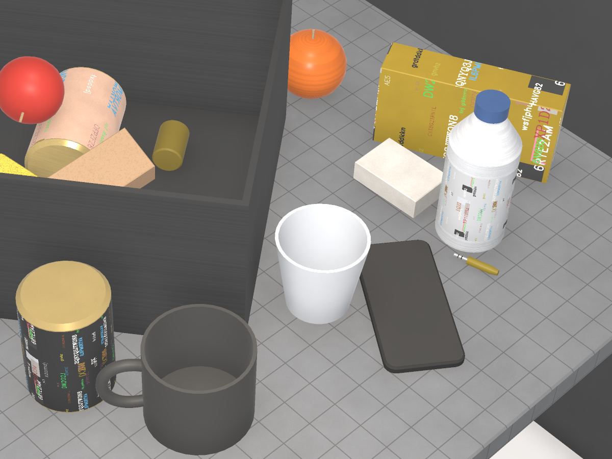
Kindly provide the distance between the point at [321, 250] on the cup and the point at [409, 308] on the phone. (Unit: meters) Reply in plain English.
Around 0.09 m.
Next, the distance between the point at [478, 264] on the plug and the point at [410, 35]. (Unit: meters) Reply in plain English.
That's roughly 0.34 m.
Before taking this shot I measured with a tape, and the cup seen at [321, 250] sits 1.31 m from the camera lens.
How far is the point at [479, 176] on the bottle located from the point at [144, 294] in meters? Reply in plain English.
It comes to 0.31 m.
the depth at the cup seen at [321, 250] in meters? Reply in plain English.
The camera is 1.31 m from the cup seen at [321, 250].
